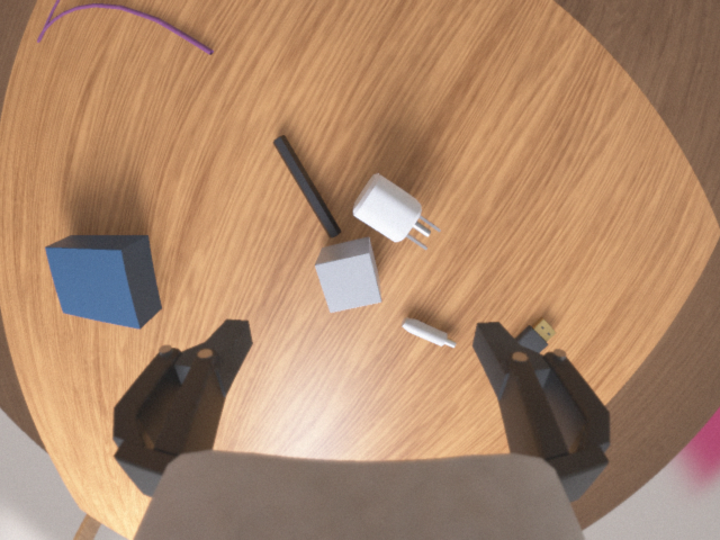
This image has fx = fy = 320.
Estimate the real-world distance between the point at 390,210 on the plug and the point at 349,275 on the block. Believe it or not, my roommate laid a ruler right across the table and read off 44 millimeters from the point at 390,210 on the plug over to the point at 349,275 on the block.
44 millimeters.
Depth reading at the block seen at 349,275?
178 millimeters.
